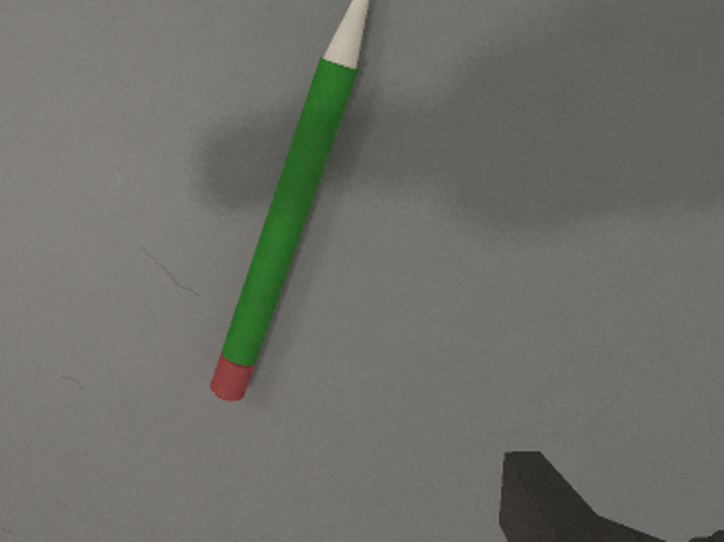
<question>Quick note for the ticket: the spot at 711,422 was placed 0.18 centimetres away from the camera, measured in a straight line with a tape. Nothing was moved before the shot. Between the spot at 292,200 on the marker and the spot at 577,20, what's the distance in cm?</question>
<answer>Approximately 9.5 centimetres.</answer>
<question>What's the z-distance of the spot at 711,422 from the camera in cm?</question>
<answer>I think there's been a mix-up: it looks like 26.3 centimetres, not 0.18 centimetres.</answer>
